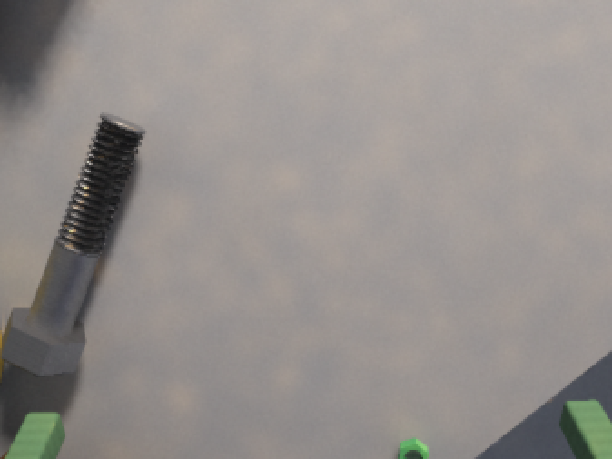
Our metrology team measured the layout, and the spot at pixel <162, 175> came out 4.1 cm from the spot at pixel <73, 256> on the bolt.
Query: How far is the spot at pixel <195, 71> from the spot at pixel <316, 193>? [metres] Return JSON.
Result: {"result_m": 0.058}
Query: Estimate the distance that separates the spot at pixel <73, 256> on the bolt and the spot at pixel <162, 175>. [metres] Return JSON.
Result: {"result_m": 0.041}
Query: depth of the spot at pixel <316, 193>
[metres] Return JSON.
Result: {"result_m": 0.219}
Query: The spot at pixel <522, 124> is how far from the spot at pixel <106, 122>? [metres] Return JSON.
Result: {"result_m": 0.133}
